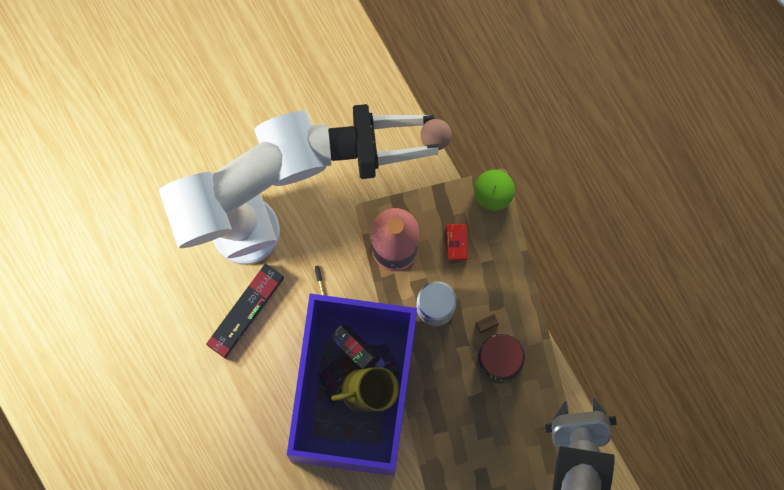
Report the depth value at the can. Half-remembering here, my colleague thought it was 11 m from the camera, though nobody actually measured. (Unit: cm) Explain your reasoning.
Physical span ≈ 7.4 cm
Endpoints: (416, 303), (456, 303)
Span in the image = 456 - 416 = 40 px
Focal length ≈ 2750 px
Distance from the camera = focal length * physical span / span in the image = 2750 * 7.4 / 40 = 508.8 cm
